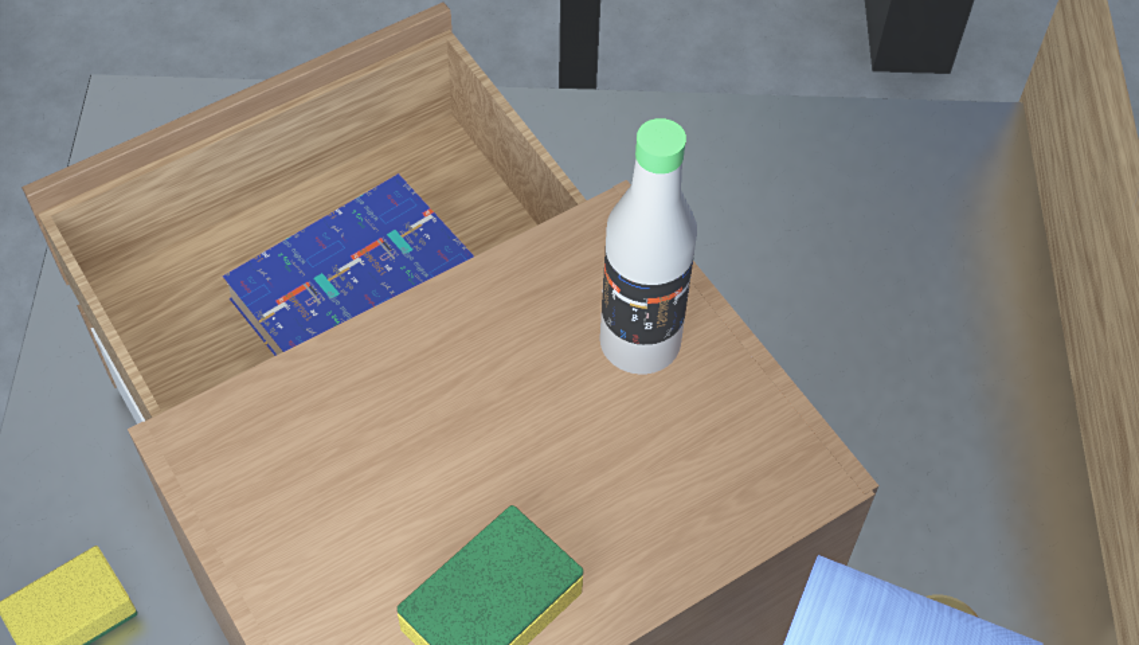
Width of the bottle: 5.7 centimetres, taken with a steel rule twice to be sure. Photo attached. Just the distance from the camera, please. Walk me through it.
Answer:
True size = 5.7 cm (as stated)
Opposite edges: (607, 243), (694, 249)
Size in pixels = √((694 − 607)² + (249 − 243)²) = 87 px
Focal length ≈ 1560 px
Depth = focal length × true size / size in pixels = 1560 × 5.7 / 87 = 102.2 cm
